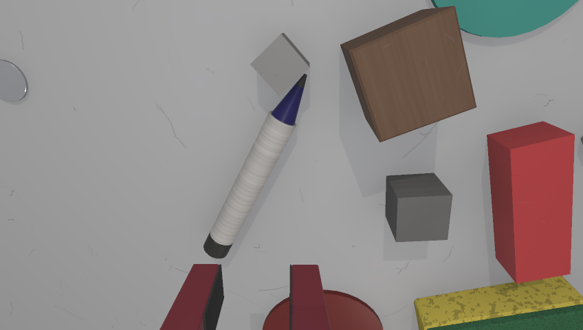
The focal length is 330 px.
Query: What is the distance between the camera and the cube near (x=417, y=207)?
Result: 183 mm.
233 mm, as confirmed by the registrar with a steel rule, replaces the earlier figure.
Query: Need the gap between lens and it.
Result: 233 mm.
